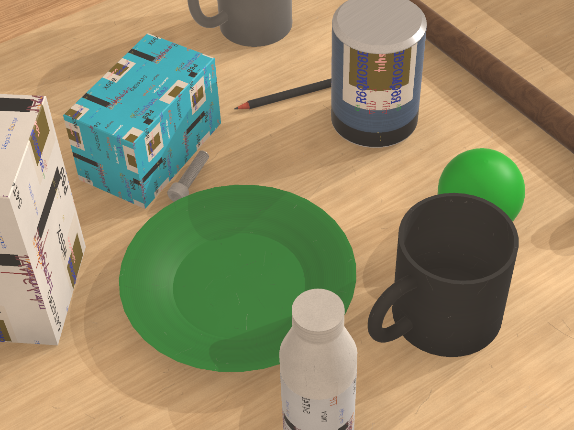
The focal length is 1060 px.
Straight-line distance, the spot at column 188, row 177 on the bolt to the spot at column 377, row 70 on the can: 17.4 cm.
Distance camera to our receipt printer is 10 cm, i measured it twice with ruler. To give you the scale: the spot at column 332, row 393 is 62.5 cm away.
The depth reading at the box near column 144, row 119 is 80.8 cm.
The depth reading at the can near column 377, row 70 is 81.7 cm.
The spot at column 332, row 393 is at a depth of 62.5 cm.
